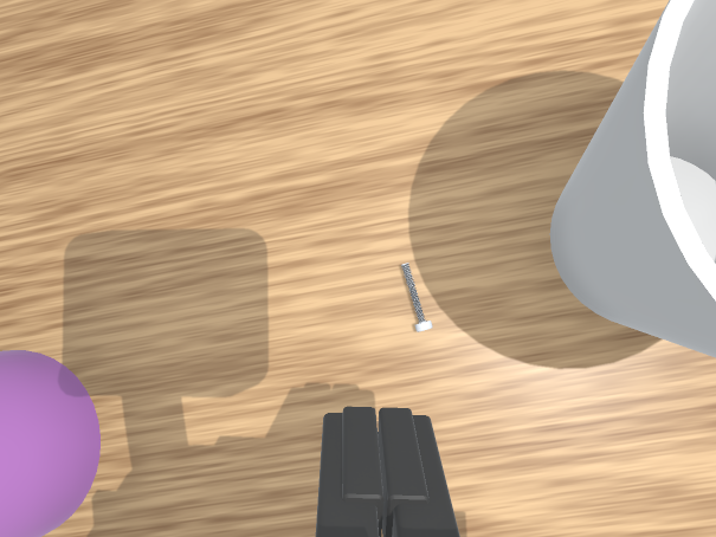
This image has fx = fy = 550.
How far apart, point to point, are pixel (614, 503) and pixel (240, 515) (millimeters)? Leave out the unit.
124

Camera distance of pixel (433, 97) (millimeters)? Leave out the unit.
197

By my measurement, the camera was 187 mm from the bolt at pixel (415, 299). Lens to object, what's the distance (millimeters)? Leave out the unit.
187

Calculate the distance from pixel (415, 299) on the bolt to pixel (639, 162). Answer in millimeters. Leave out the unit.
109

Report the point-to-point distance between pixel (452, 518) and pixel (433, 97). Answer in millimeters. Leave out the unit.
143

